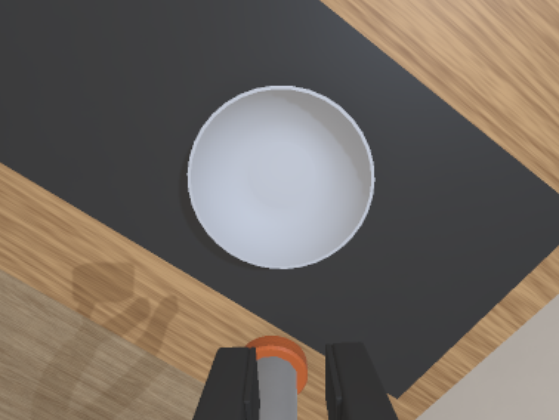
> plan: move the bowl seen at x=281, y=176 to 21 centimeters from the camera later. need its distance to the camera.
Approximately 35.2 centimeters.
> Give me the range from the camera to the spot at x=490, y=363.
Approximately 58.5 centimeters.
